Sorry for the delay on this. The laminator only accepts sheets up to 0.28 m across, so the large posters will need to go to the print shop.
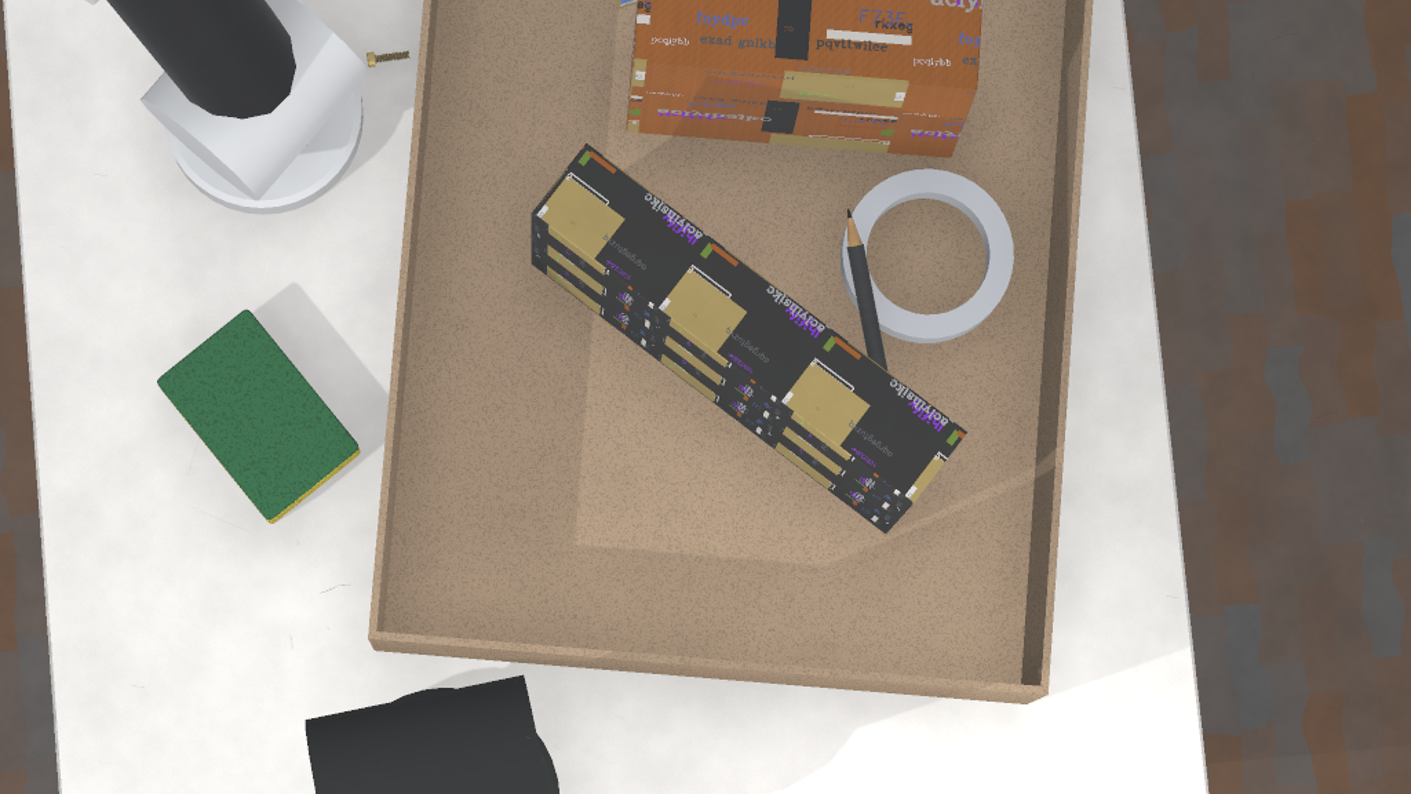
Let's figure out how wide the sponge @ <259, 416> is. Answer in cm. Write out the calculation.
Distance from the camera: about 285.0 cm
Endpoints: (213, 453), (304, 379)
Span in pixels = sqrt((304 - 213)^2 + (453 - 379)^2) = 117 px
Focal length: about 4680 px
Physical span = distance from the camera * span in pixels / focal length = 285.0 * 117 / 4680 = 7.1 cm
